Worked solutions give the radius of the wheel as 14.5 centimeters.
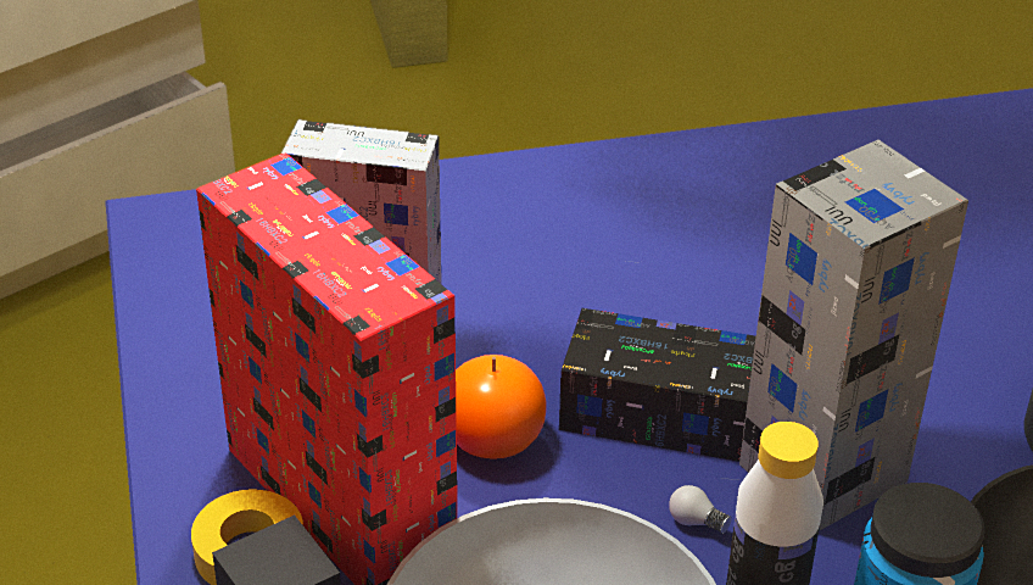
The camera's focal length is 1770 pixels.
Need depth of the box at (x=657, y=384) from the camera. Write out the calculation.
Physical size ≈ 7.9 cm
Endpoints: (645, 443), (665, 322)
Size in pixels = √((665 − 645)² + (443 − 322)²) = 123 px
Distance from the camera = focal length × physical size / size in pixels = 1770 × 7.9 / 123 = 113.7 cm
